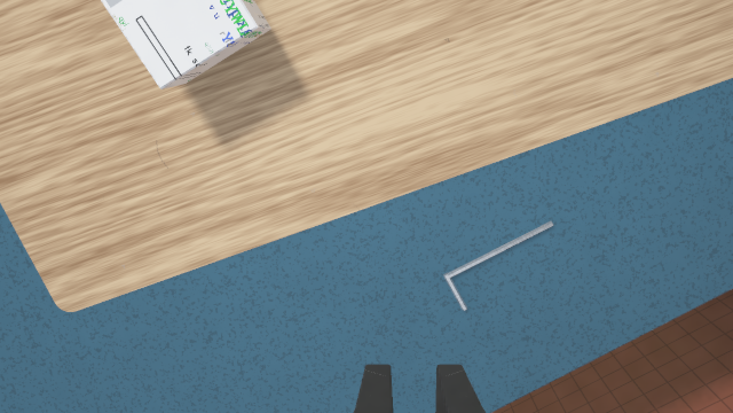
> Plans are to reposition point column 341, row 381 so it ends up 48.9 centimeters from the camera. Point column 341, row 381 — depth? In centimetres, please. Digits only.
35.9
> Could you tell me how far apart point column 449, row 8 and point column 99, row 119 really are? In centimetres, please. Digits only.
19
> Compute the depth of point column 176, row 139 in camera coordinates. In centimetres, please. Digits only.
32
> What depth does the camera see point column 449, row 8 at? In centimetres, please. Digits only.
30.3
